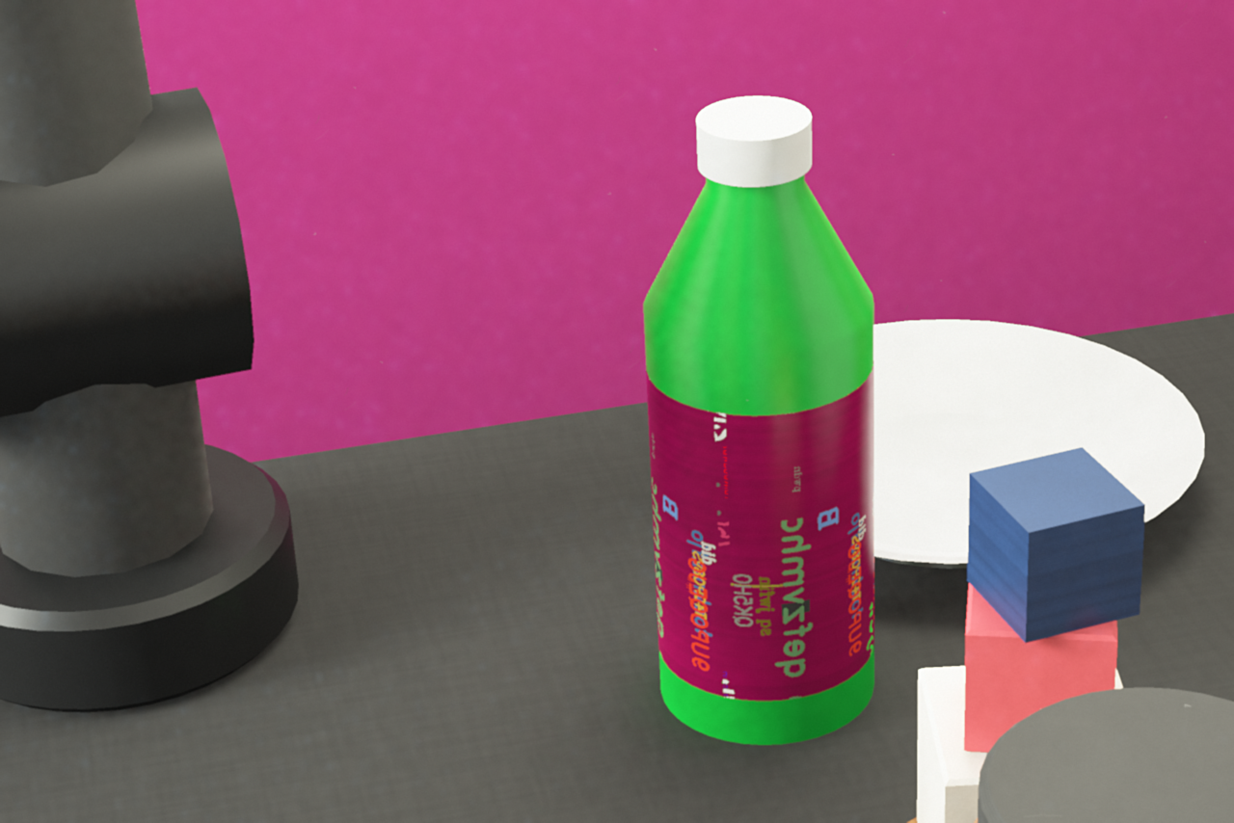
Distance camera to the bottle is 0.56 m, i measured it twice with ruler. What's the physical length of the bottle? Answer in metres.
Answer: about 0.142 m
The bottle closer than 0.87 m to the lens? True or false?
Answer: true
